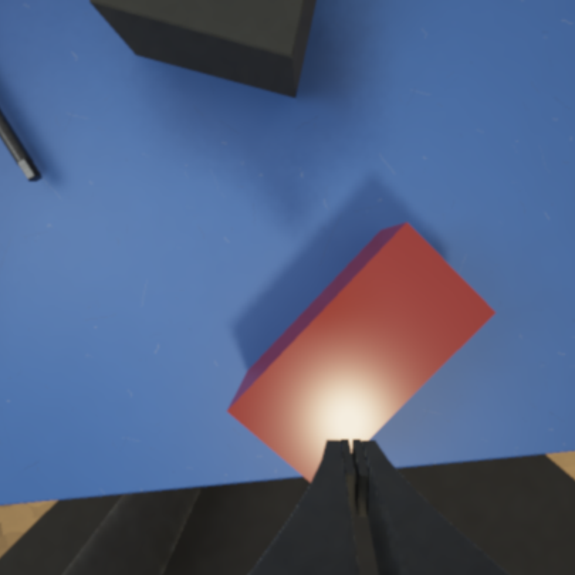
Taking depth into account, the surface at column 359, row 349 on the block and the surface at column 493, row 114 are 0.165 m apart.
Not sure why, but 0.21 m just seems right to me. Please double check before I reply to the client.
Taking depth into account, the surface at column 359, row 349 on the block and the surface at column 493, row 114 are 0.165 m apart.
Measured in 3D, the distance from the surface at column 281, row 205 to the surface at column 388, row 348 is 0.111 m.
